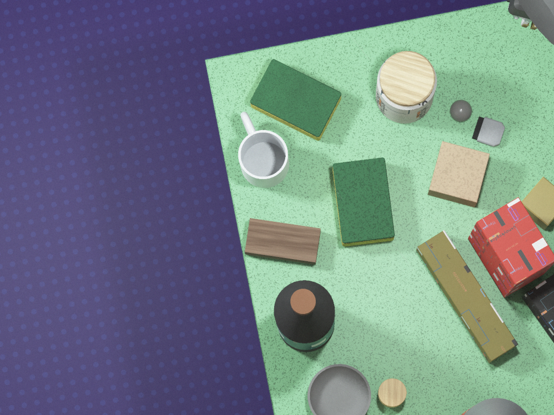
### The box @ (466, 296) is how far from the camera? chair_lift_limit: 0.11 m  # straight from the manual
The box @ (466, 296) has a depth from the camera of 2.58 m.

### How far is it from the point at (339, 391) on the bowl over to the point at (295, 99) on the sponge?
Between the point at (339, 391) on the bowl and the point at (295, 99) on the sponge, the distance is 0.39 m.

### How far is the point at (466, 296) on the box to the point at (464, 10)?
A straight line from the point at (466, 296) on the box to the point at (464, 10) would be 0.4 m long.

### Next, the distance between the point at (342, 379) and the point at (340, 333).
Going straight from the point at (342, 379) to the point at (340, 333) covers 0.06 m.

